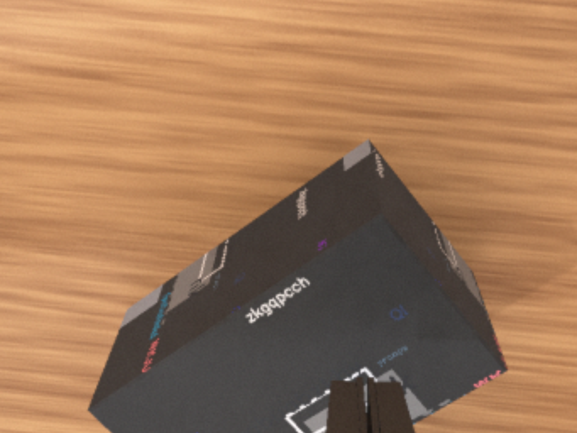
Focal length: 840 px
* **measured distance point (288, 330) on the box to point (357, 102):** 7.1 centimetres
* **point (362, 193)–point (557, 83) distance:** 6.9 centimetres
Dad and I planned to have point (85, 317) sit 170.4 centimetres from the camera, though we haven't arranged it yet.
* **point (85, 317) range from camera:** 27.4 centimetres
